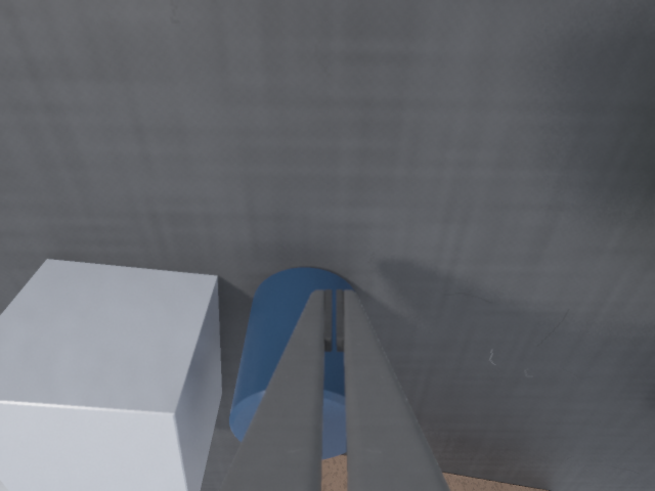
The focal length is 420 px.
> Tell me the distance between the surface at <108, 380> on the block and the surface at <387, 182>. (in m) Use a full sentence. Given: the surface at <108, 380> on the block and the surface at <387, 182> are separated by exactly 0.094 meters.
Measured point to point, the surface at <108, 380> on the block and the surface at <387, 182> are 0.094 meters apart.
